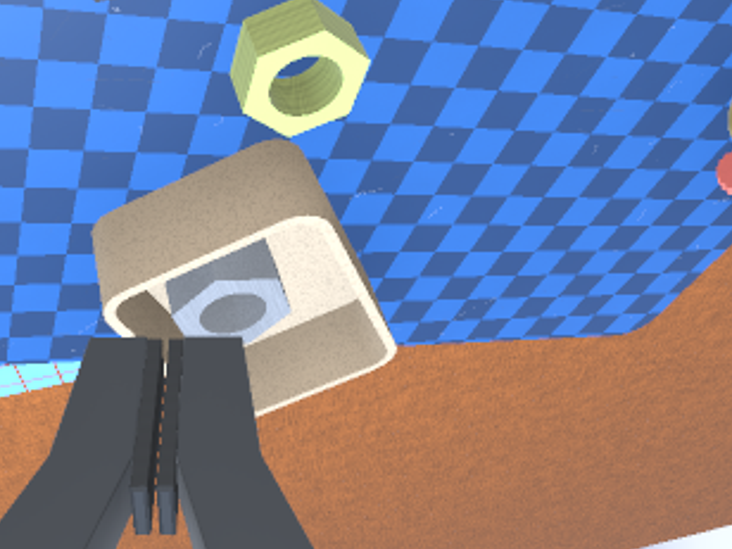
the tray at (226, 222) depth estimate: 24.5cm
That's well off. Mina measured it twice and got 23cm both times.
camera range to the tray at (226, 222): 23cm
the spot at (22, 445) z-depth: 190.1cm
